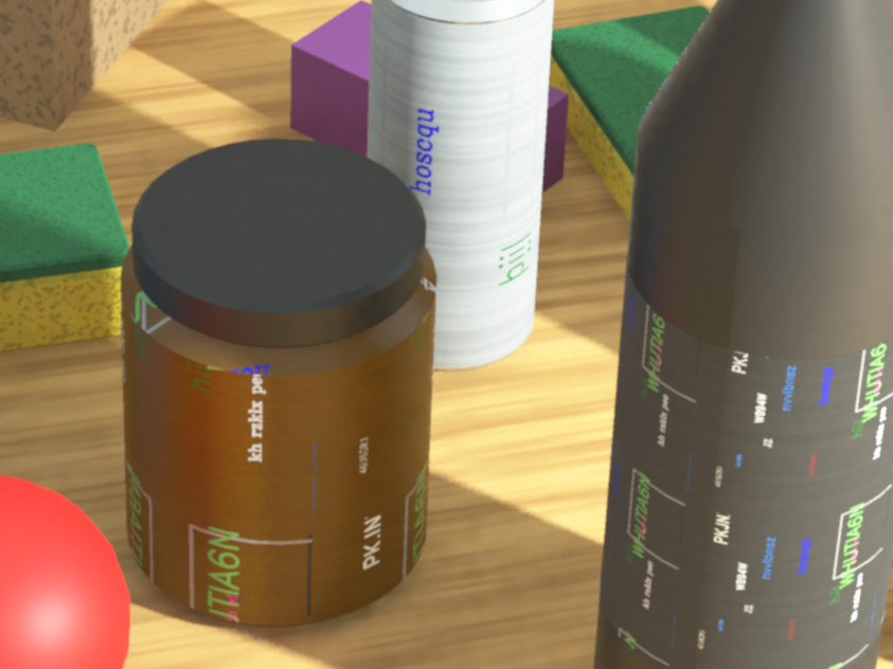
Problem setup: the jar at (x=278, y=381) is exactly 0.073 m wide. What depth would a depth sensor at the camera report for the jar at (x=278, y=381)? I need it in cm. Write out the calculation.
Actual span ≈ 7.3 cm (given)
Edge pixels: (123, 382), (431, 382)
Span in the image = 431 - 123 = 308 px
Focal length ≈ 3500 px
Distance = focal length · actual span / span in the image = 3500 · 7.3 / 308 = 83.0 cm
